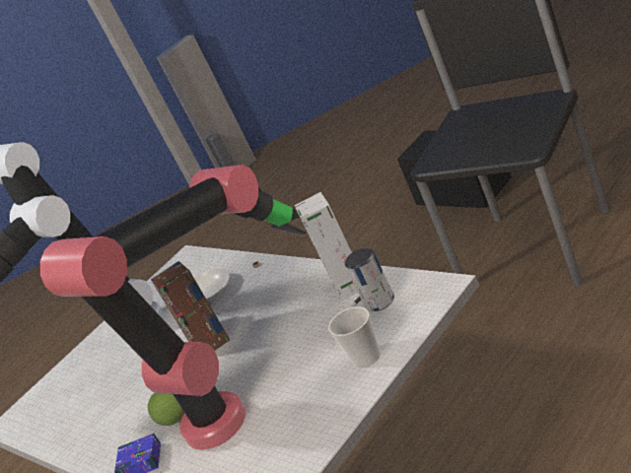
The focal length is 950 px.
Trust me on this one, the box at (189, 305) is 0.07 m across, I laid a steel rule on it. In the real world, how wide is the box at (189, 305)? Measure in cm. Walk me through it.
Physical size = 7.0 cm (from the question)
There's nothing to calculate: the width is 7.0 cm.
